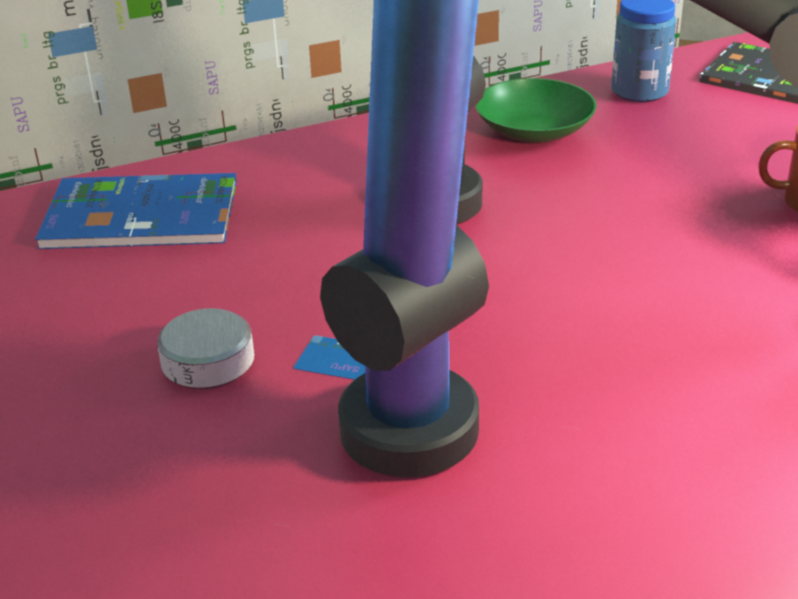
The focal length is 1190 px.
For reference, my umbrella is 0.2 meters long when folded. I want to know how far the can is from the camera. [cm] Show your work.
Actual size: about 8.2 cm
Edges: (160, 356), (251, 341)
Apparent size = sqrt((251 - 160)^2 + (356 - 341)^2) = 92 px
Distance = focal length * actual size / apparent size = 1190 * 8.2 / 92 = 106.1 cm
